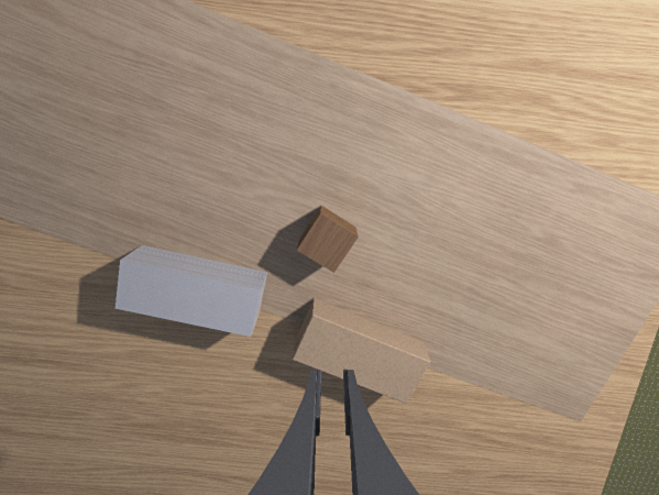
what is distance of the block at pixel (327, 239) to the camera 33.8 cm
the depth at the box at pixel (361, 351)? 36.2 cm
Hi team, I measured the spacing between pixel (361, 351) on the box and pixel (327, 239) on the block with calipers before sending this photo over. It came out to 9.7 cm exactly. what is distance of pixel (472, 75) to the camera 33.9 cm
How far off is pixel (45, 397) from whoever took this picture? 41.6 cm
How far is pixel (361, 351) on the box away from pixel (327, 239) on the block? 9.7 cm
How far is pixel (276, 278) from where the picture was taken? 38.3 cm
